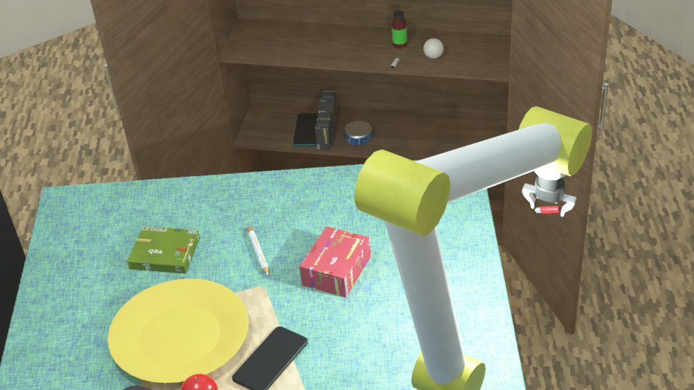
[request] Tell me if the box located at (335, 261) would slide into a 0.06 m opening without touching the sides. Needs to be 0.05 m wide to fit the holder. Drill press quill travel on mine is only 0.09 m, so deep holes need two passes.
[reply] No.
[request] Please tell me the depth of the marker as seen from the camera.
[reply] 2.27 m.
